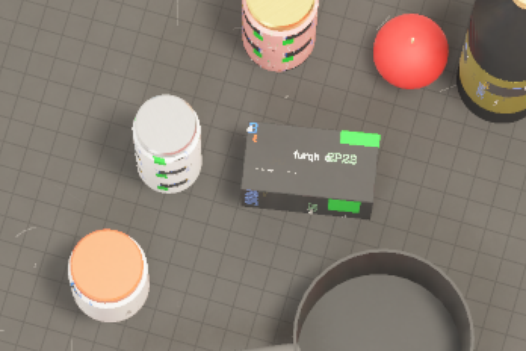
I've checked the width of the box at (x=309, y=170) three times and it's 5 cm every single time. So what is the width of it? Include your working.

Physical size = 5.0 cm (given)
So the width is 5.0 cm.
